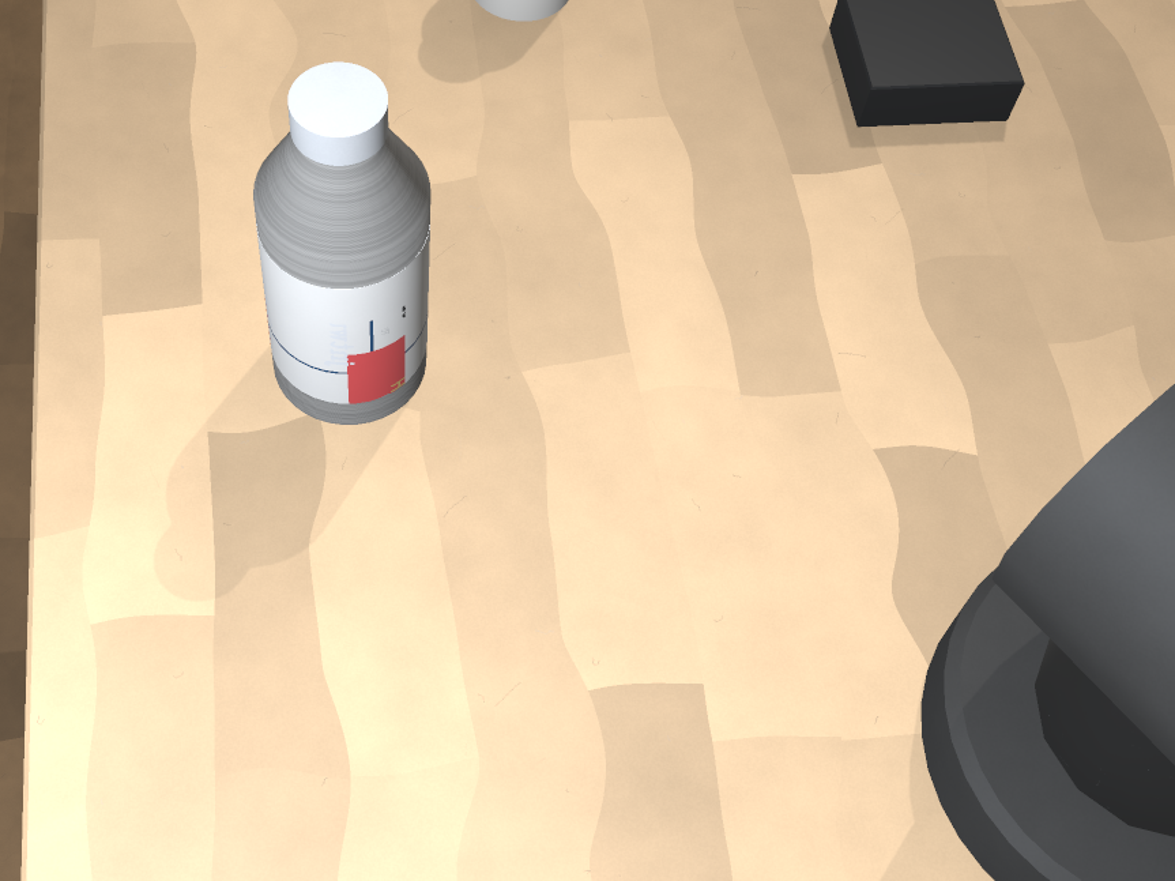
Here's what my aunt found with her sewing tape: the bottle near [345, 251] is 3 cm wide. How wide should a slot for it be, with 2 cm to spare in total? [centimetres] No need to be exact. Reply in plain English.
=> It works out to 5 cm.
